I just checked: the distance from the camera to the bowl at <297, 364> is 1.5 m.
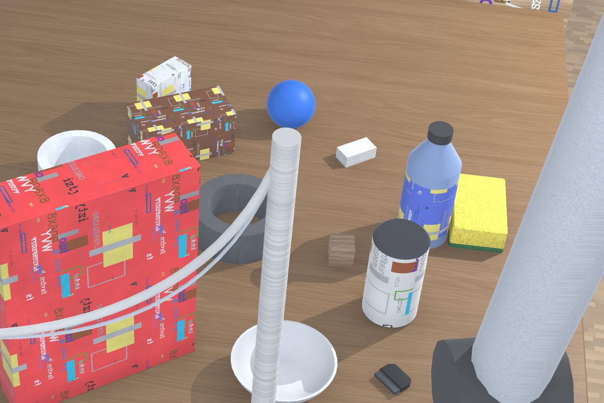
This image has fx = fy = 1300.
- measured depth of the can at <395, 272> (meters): 1.49
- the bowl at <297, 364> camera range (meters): 1.5
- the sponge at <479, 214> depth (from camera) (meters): 1.67
